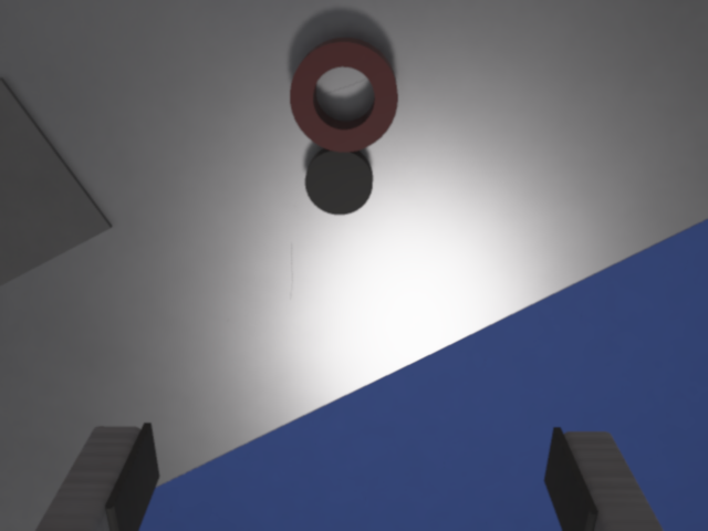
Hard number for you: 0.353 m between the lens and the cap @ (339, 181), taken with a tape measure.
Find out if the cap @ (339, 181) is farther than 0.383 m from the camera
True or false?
False.
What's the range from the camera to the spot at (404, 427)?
1.622 m.
